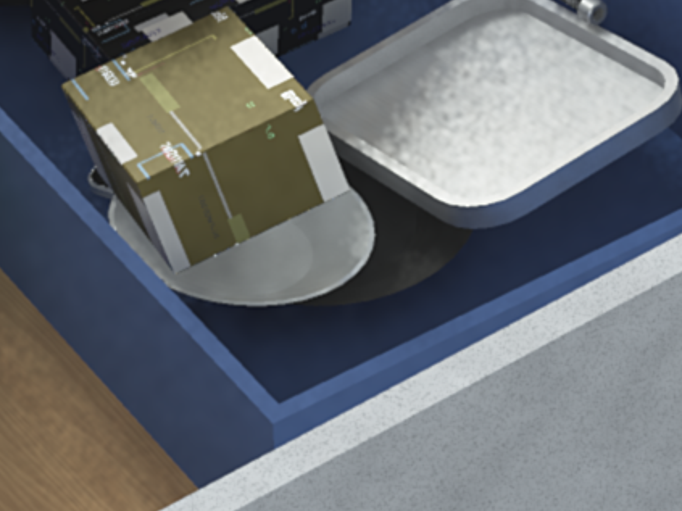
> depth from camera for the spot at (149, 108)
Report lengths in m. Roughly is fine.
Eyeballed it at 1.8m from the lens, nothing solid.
2.3
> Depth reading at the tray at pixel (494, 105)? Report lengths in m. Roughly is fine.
2.4
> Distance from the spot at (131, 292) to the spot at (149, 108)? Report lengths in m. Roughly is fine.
0.1
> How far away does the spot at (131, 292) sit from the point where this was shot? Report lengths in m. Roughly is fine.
2.2
